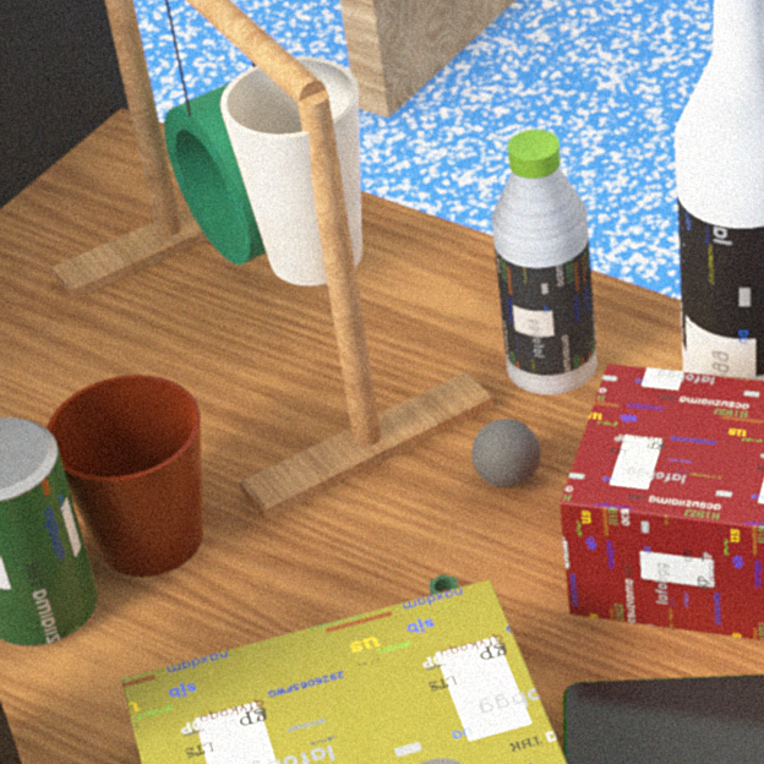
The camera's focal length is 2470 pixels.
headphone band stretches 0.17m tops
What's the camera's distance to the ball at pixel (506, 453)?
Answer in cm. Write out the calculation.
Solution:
Real span ≈ 3.9 cm
Opposite edges: (481, 429), (529, 476)
Apparent span = √((529 − 481)² + (476 − 429)²) = 67 px
Depth = focal length × real span ÷ apparent span = 2470 × 3.9 ÷ 67 = 143.8 cm
